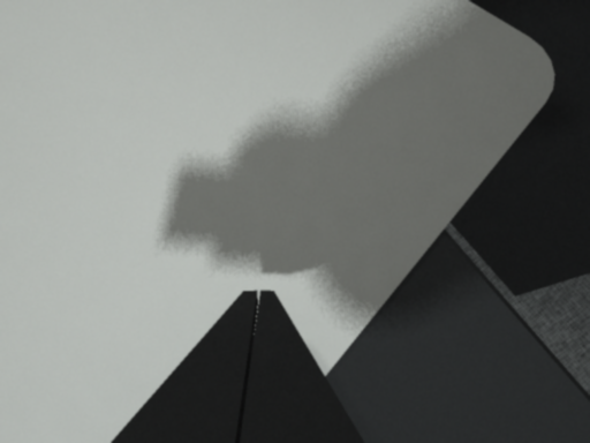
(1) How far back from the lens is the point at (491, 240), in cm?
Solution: About 84.5cm
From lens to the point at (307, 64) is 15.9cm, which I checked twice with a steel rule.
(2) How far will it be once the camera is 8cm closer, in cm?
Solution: 7.9cm
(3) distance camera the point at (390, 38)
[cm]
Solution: About 16cm
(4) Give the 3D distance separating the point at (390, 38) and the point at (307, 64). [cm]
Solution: About 3cm
